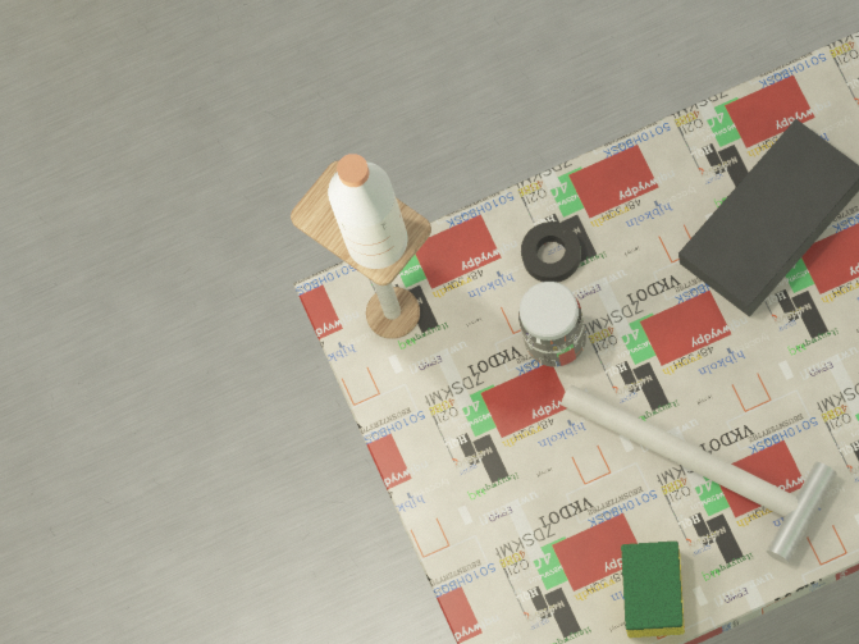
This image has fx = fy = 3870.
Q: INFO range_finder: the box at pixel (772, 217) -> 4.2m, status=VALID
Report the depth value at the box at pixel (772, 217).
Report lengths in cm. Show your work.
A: Depth = 420.0 cm (your figure)
So the depth is 420.0 cm.
